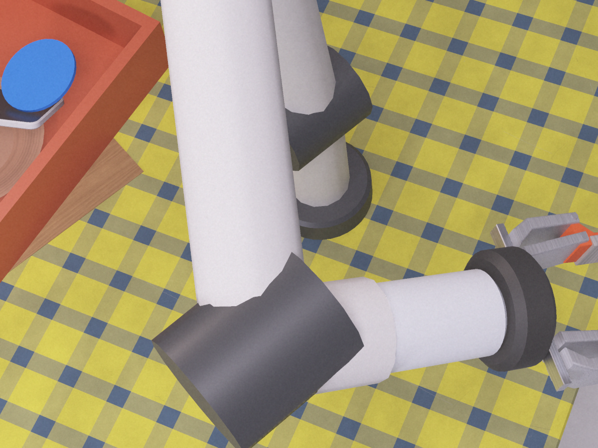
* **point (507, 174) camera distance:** 123.7cm.
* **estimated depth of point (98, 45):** 135.1cm.
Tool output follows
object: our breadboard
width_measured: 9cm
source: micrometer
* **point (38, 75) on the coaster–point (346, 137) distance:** 33cm.
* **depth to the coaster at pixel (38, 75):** 126.4cm.
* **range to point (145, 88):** 131cm.
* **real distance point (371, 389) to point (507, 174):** 26.8cm.
